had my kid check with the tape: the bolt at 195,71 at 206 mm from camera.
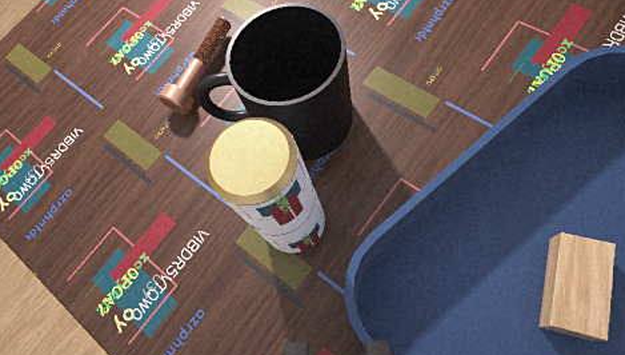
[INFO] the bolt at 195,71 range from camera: 206 mm
